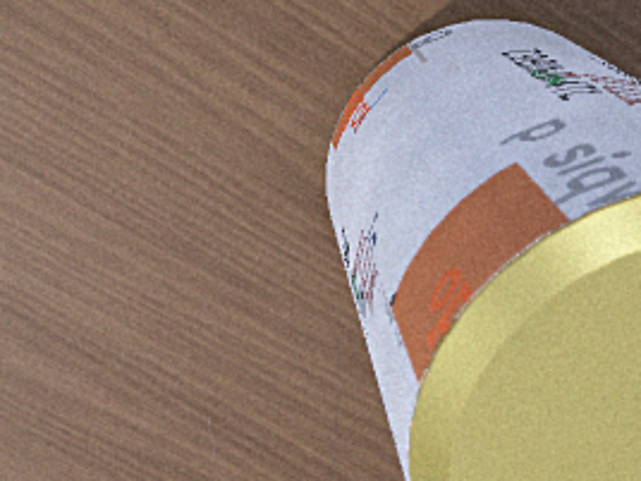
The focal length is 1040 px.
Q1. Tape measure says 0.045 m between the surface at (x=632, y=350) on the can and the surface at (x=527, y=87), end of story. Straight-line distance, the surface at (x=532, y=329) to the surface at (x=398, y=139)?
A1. Approx. 0.052 m

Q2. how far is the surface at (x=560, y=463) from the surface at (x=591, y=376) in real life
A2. Approx. 0.009 m

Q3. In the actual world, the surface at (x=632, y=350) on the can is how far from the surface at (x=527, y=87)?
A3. 0.045 m

